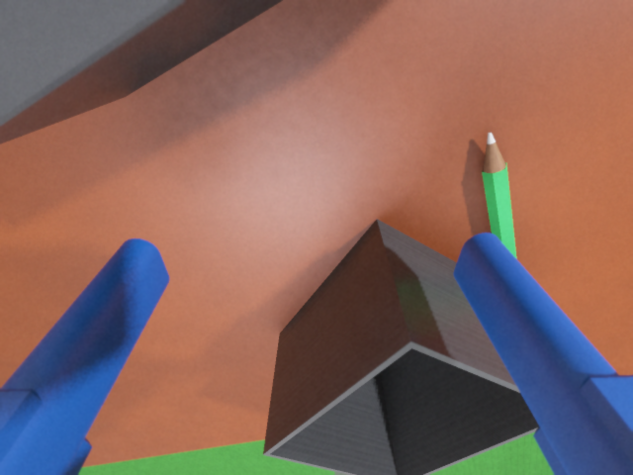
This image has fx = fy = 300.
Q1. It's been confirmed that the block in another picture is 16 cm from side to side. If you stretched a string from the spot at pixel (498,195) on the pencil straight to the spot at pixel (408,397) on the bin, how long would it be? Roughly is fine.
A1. Approx. 14 cm

